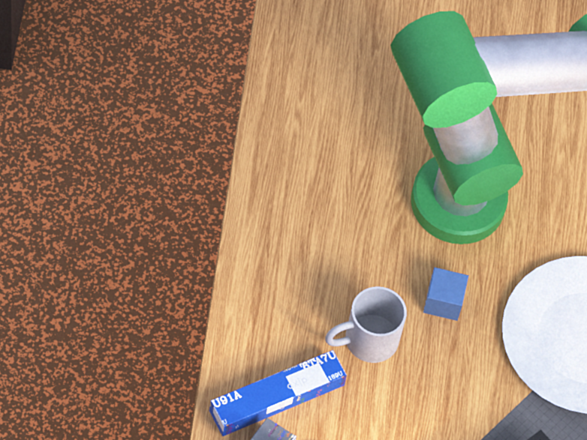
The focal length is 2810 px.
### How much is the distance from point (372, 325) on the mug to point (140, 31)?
122 cm or so.

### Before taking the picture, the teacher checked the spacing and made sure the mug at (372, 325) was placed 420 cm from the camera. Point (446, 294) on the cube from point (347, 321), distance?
I get 17 cm.

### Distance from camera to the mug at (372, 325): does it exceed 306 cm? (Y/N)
Y

